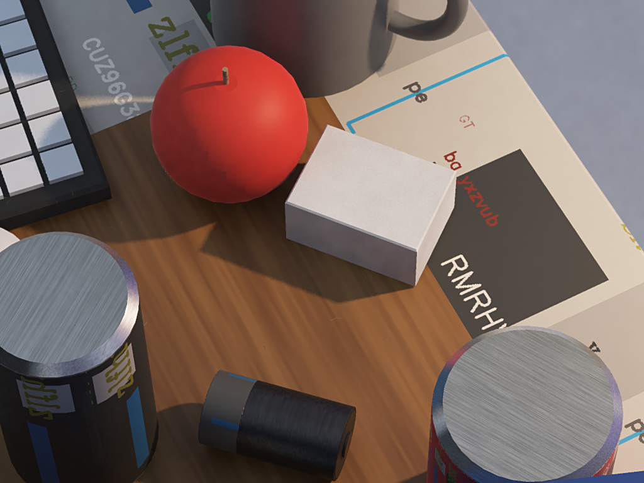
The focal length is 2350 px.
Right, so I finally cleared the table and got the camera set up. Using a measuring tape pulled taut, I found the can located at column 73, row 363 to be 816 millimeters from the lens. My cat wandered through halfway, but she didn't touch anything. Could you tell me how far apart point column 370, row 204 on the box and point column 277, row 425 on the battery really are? 106 millimeters
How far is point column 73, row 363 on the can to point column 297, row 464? 120 millimeters
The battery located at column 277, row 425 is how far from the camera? 893 millimeters
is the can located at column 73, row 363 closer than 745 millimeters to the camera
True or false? false
